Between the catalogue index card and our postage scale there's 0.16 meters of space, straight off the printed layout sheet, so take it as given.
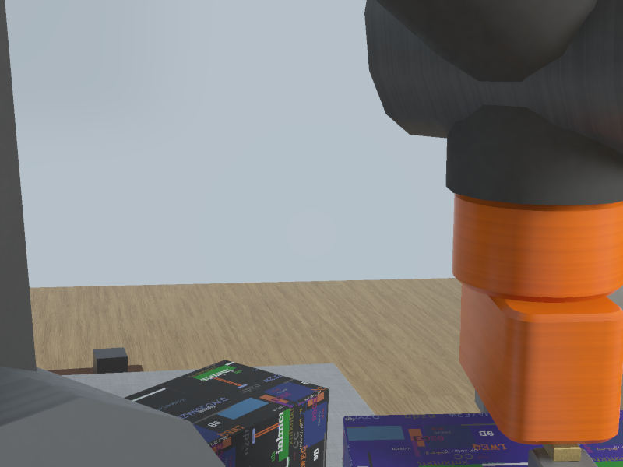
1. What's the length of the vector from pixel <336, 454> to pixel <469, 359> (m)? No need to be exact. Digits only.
0.27
